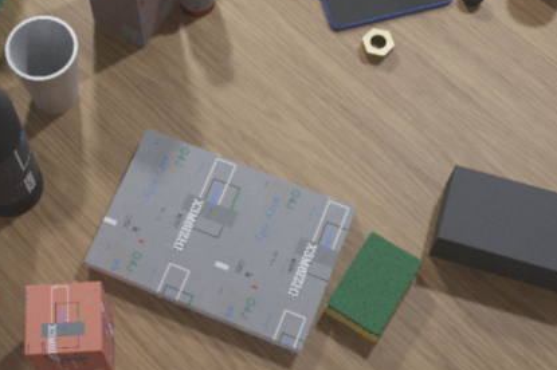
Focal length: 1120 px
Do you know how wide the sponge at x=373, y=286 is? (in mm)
My estimate is 62 mm.
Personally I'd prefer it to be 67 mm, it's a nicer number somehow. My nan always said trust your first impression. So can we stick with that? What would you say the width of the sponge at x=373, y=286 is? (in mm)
Just about 62 mm.
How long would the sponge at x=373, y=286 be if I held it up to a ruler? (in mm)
100 mm, roughly.
